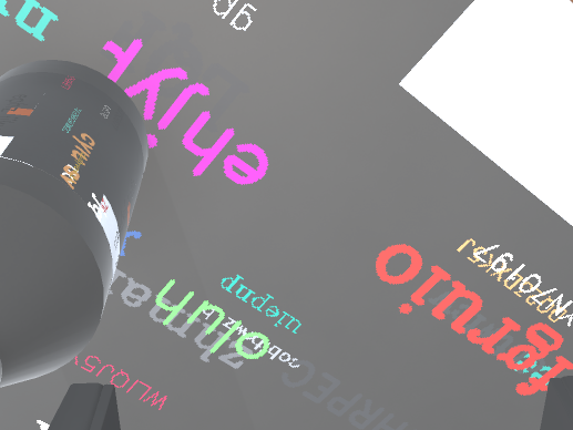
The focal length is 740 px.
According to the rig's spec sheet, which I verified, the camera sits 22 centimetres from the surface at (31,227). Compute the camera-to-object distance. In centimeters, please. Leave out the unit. 22
